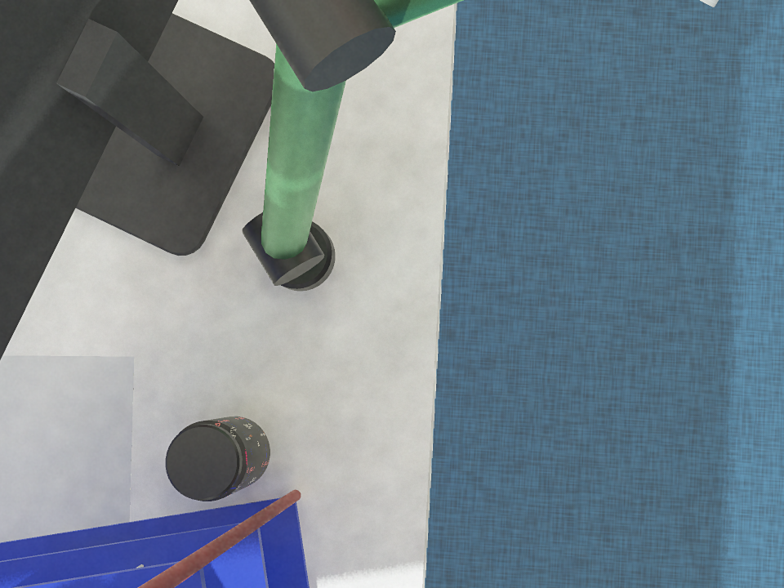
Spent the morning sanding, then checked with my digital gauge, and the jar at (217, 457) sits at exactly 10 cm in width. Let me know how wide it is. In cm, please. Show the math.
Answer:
True size ~ 10.0 cm (given)
Answer: 10.0 cm
